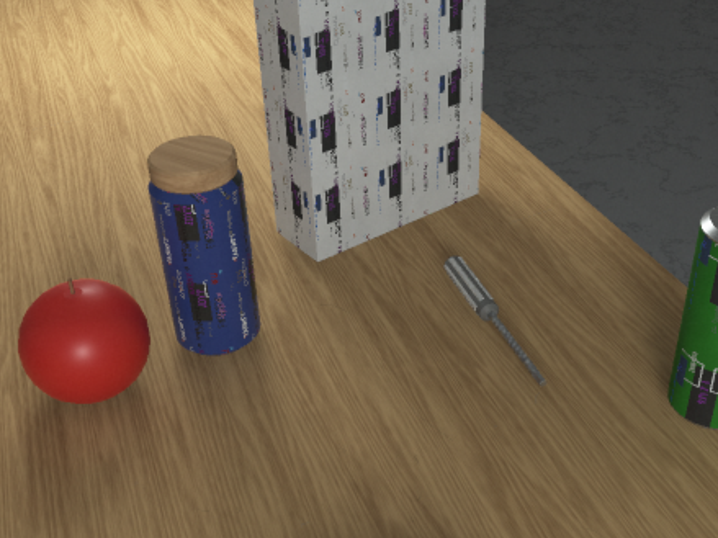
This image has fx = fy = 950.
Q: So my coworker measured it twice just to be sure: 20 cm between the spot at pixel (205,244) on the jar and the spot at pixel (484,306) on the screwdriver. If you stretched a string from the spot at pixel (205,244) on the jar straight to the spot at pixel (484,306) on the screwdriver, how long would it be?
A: 20 cm
